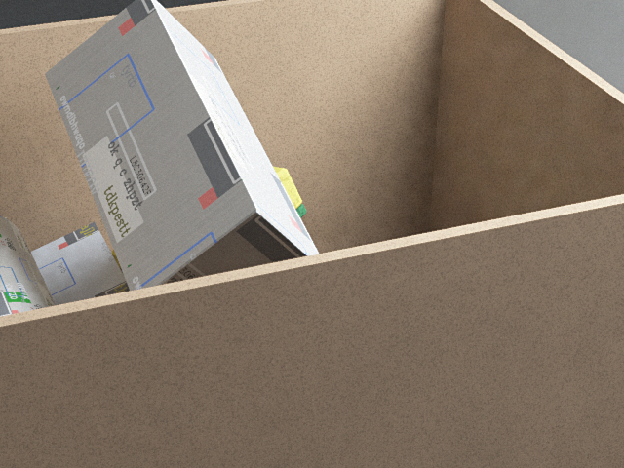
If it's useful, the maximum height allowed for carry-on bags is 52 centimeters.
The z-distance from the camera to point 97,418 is 60 centimeters.
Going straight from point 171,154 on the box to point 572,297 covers 20 centimeters.
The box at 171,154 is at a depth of 69 centimeters.
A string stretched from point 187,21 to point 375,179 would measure 18 centimeters.
